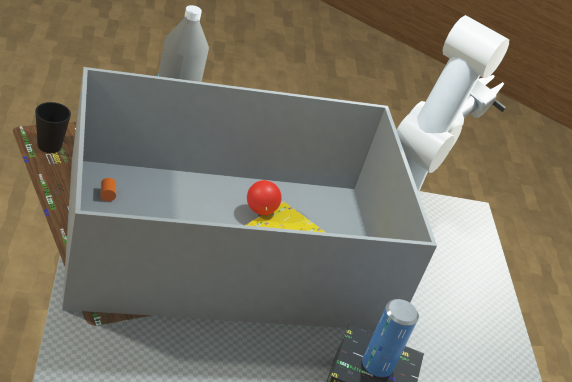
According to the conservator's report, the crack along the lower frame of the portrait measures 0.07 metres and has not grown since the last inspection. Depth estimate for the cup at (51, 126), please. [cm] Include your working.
Actual size ~ 5.9 cm
Endpoints: (36, 127), (67, 127)
Size in pixels = 67 - 36 = 31 px
Focal length ~ 940 px
Distance = focal length * actual size / size in pixels = 940 * 5.9 / 31 = 178.9 cm
